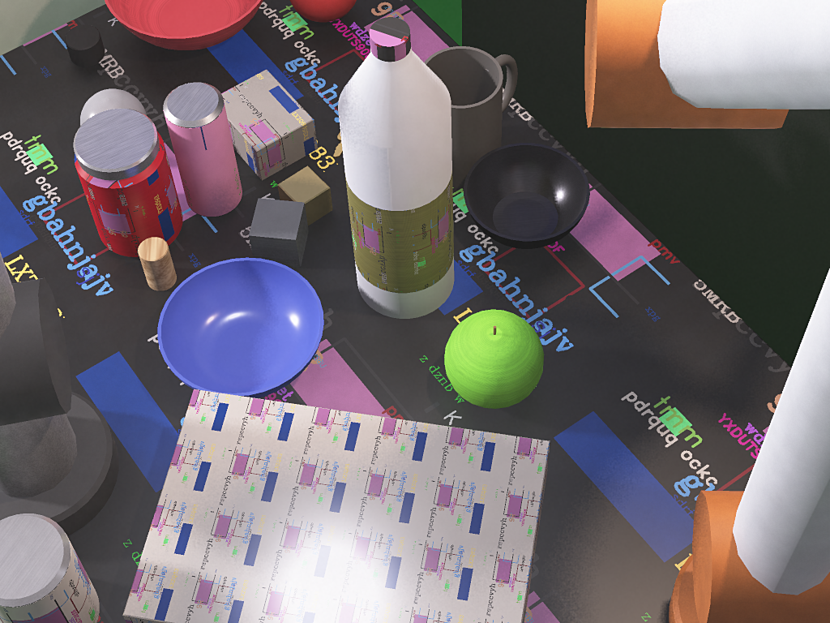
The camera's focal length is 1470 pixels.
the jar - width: 8 cm
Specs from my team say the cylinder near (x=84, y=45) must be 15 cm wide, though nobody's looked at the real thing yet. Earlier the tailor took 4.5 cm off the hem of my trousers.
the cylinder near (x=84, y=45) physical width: 4 cm
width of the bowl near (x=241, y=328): 14 cm
